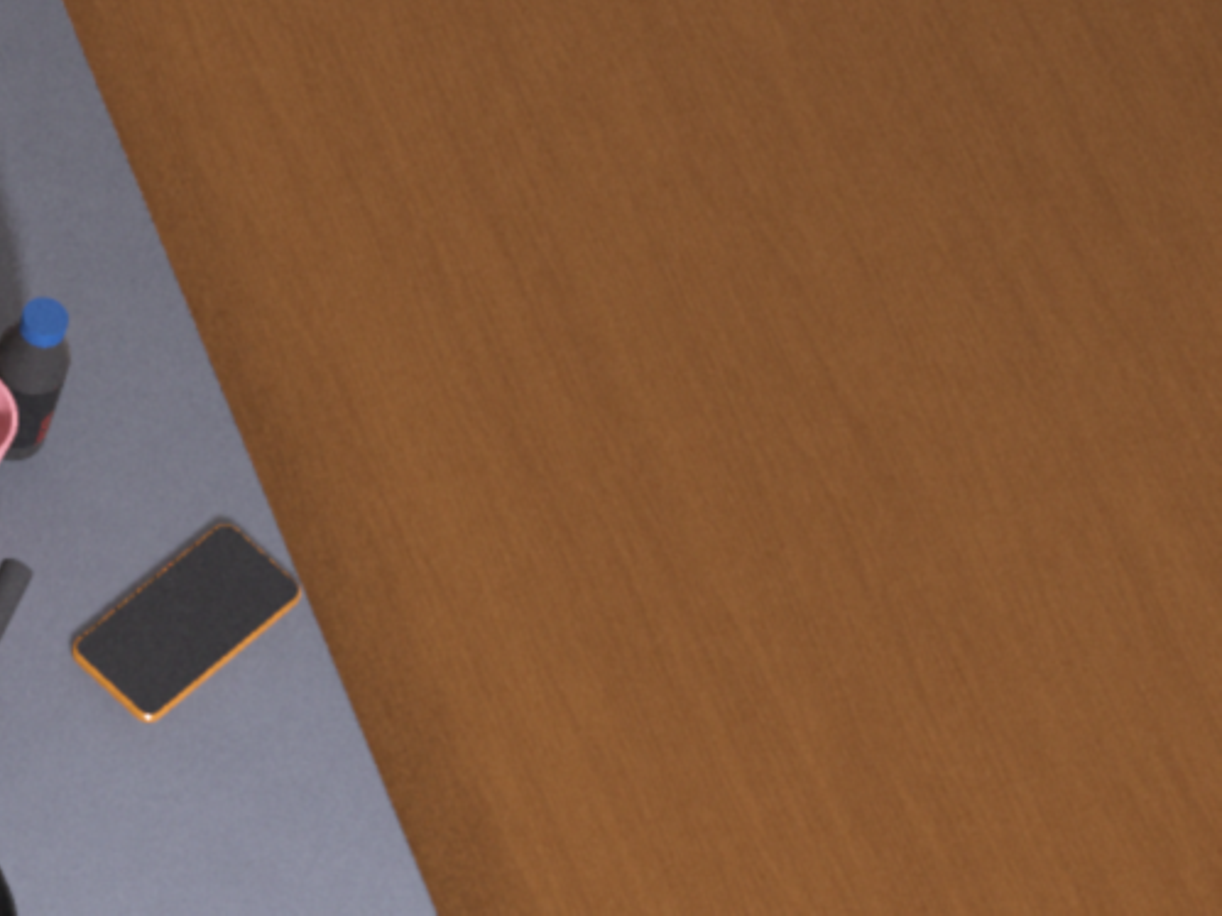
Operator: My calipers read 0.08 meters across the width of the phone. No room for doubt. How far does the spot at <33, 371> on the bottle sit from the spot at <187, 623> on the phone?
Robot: Straight line: 0.2 meters.
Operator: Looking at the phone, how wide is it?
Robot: 0.08 meters
